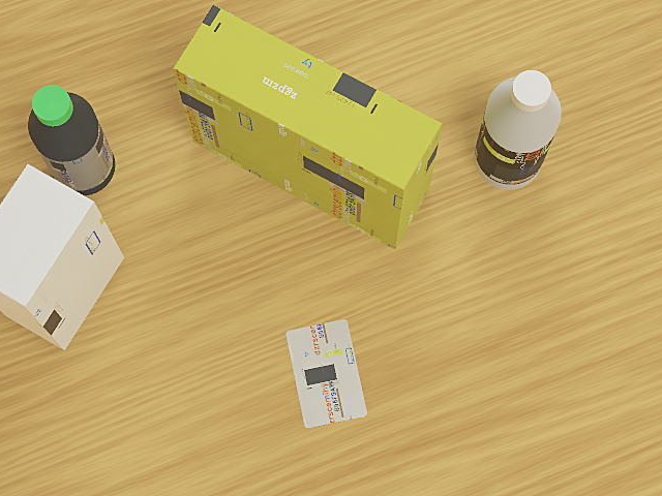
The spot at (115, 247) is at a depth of 121.3 cm.
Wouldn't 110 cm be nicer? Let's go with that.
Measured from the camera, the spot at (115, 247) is 121.3 cm away.
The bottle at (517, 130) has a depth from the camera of 115.1 cm.
